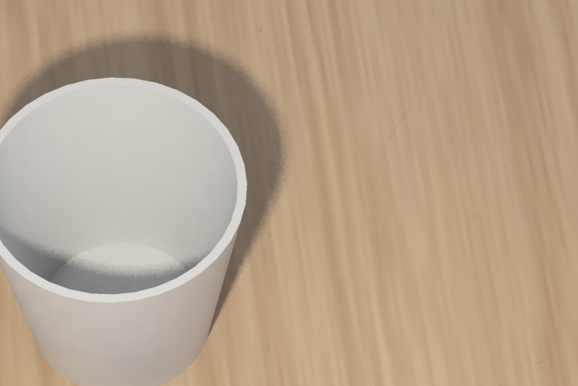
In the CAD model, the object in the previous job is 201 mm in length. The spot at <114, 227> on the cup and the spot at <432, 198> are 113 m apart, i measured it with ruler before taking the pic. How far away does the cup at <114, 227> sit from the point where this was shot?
~1237 mm.
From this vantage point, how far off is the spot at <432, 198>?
~1258 mm.
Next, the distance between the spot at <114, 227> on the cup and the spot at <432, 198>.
Roughly 113 mm. The 113 m figure must have the wrong number or unit.
